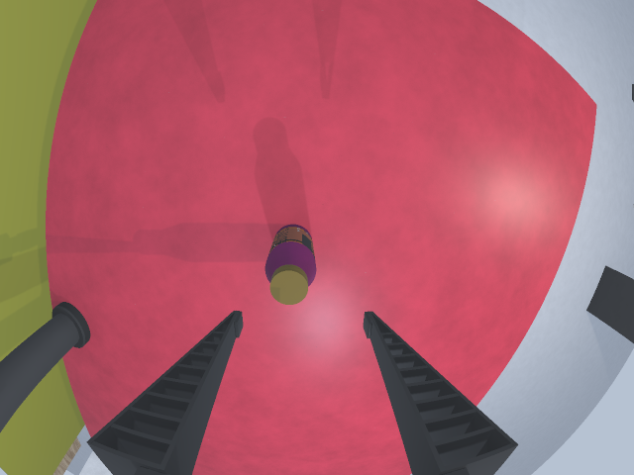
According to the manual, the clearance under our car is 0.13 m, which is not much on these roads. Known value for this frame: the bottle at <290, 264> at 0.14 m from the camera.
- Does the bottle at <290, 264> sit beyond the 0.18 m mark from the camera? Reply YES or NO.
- NO
